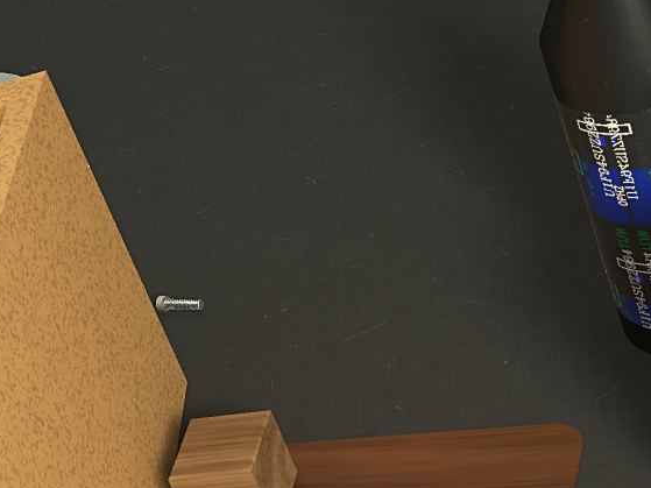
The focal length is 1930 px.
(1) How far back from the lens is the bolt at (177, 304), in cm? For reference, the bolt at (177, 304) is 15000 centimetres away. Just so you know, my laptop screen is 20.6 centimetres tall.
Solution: It looks closer to 92.7 centimetres, so I'd double-check that 15000 centimetres.
